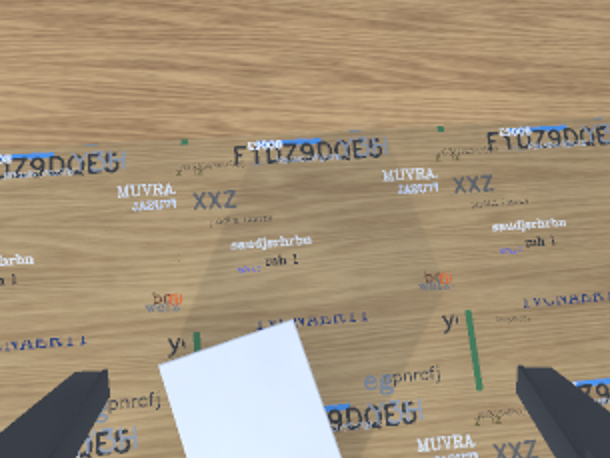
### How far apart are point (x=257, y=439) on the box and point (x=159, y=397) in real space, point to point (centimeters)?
approximately 7.2 cm

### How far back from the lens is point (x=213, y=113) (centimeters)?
approximately 41.5 cm

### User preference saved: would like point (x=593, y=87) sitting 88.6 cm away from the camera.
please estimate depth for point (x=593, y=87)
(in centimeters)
approximately 44.8 cm

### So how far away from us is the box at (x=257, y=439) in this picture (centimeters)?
approximately 32.6 cm

